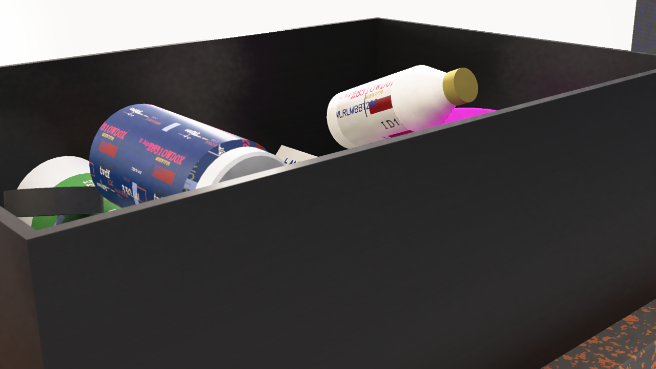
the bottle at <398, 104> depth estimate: 73cm
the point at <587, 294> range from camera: 68cm
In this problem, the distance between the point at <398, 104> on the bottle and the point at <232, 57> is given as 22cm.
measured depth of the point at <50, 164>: 69cm
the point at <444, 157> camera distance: 51cm
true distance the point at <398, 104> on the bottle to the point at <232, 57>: 22cm
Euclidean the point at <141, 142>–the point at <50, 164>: 24cm
